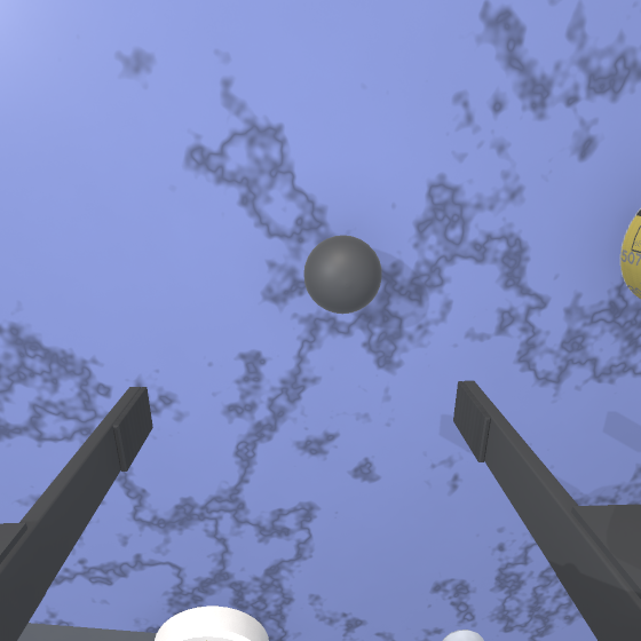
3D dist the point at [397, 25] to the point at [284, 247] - 5 inches
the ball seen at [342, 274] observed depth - 8 inches
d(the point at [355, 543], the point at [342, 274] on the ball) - 8 inches
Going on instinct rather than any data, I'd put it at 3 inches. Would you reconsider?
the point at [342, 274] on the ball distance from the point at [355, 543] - 8 inches
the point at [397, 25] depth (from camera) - 8 inches
